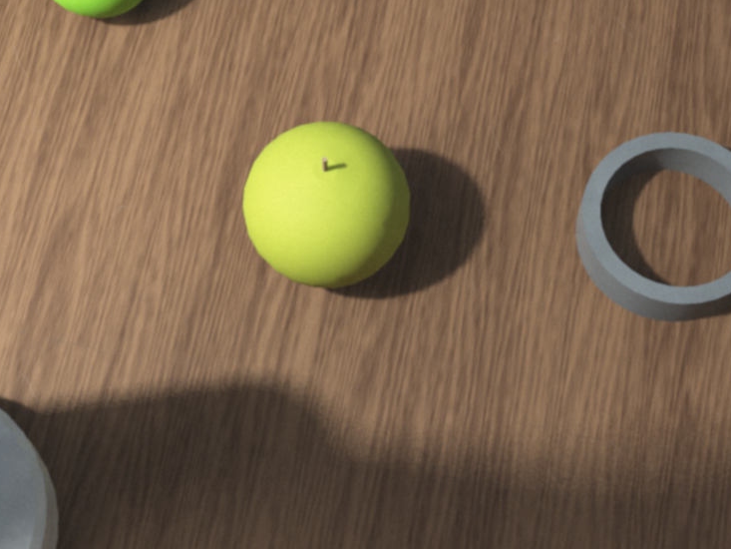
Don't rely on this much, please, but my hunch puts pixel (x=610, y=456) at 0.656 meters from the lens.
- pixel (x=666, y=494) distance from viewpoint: 0.681 meters
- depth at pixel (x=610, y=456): 0.688 meters
